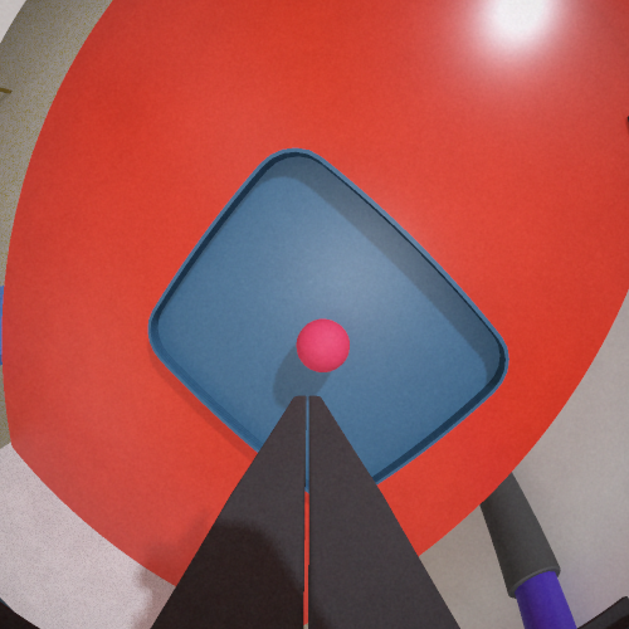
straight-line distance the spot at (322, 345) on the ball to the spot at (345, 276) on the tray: 60 mm
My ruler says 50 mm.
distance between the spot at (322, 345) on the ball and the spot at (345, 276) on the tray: 50 mm
